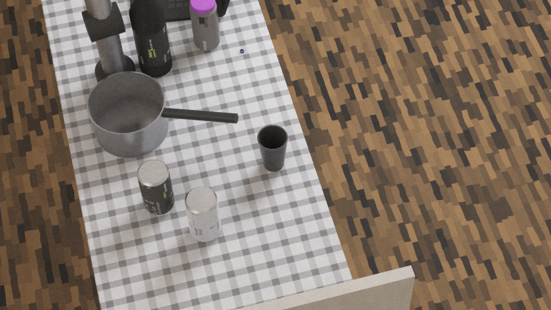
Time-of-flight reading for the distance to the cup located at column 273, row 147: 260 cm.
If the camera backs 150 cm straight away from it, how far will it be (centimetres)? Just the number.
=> 410
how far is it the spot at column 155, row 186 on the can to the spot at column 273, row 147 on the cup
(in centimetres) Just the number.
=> 32
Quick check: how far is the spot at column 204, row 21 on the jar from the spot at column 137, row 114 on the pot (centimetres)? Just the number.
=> 28
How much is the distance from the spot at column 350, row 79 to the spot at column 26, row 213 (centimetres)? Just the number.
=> 115
